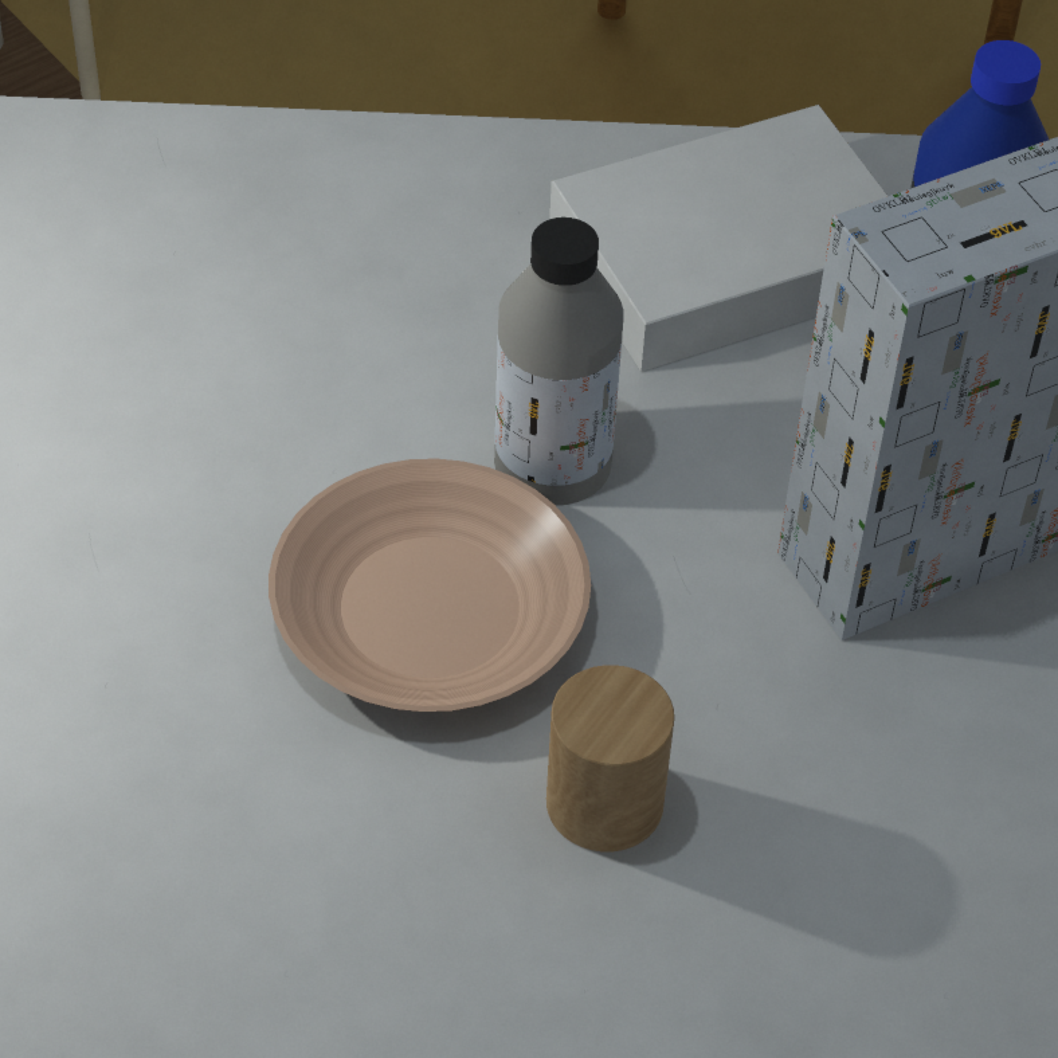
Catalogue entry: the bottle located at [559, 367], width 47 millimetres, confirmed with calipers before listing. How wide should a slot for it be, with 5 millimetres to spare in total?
52 millimetres.
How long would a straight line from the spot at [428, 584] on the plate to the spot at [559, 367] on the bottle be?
102 millimetres.
